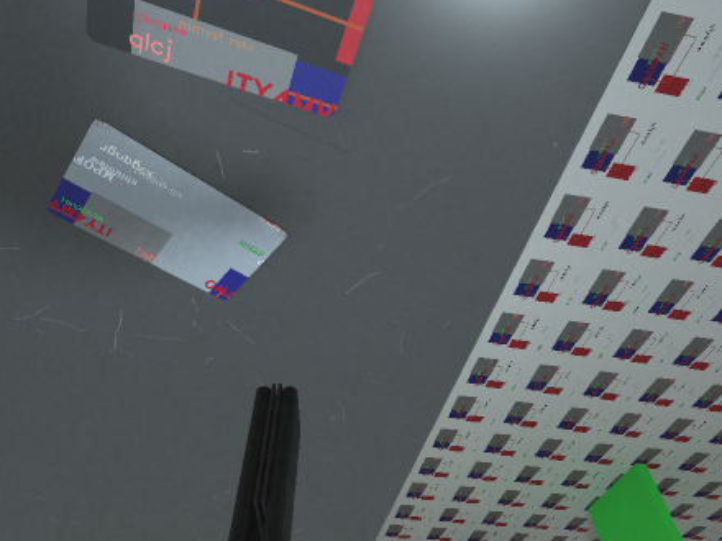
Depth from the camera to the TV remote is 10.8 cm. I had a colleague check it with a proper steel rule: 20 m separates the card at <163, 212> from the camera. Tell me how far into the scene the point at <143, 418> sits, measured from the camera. 30.5 cm
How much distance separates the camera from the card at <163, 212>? That 20 m doesn't fit this picture. I'd estimate 20 cm.
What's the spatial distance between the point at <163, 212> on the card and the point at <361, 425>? 18.6 cm
